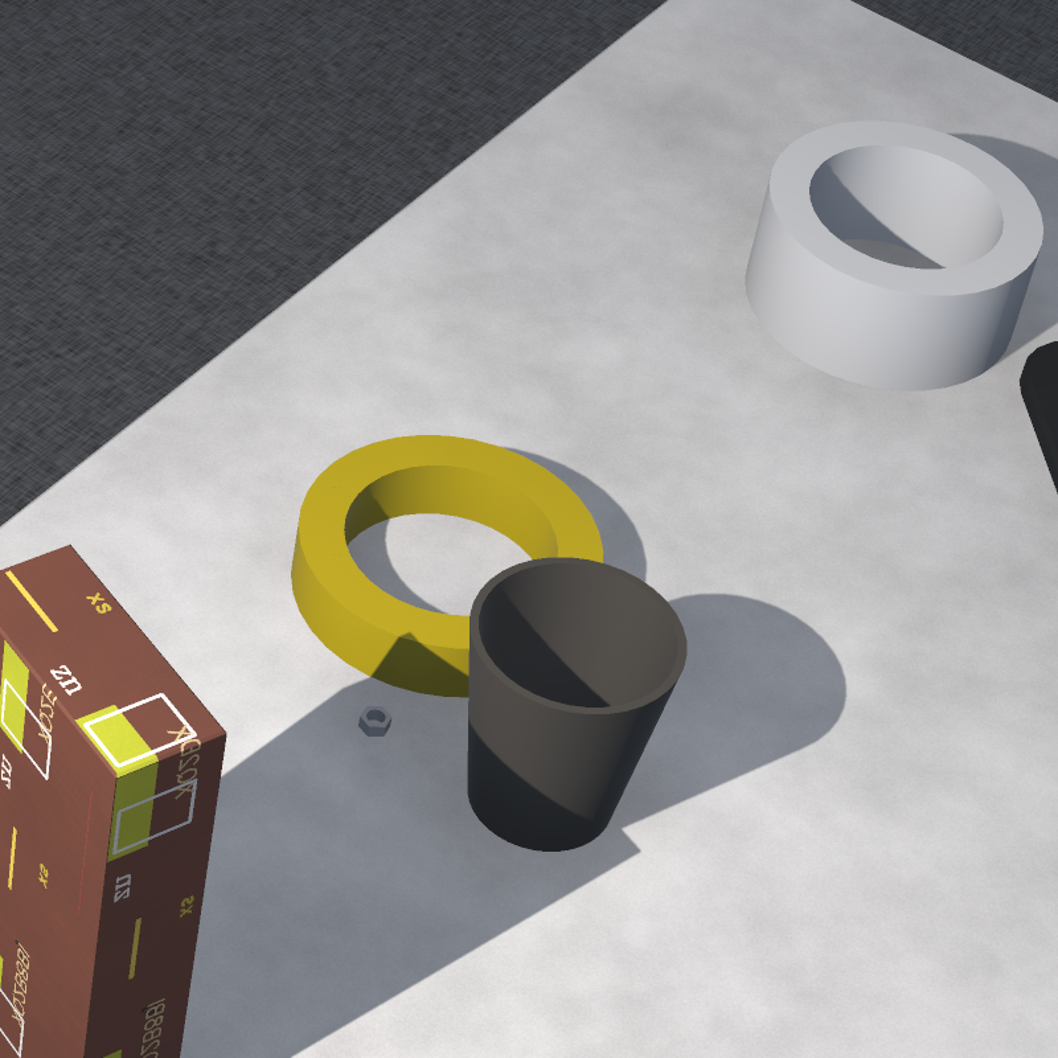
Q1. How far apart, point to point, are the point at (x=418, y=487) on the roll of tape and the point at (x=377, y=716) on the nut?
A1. 106 mm.

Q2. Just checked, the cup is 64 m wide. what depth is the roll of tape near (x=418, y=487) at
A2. 1325 mm.

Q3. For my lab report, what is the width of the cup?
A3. I think there's been a mix-up: it looks like 64 mm, not 64 m.

